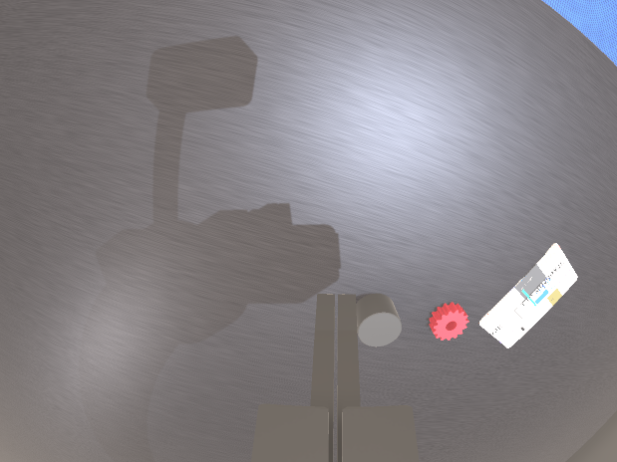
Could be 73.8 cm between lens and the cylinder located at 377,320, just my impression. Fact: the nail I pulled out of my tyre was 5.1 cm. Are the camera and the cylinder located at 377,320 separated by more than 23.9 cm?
no
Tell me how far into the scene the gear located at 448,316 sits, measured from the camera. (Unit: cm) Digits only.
19.8
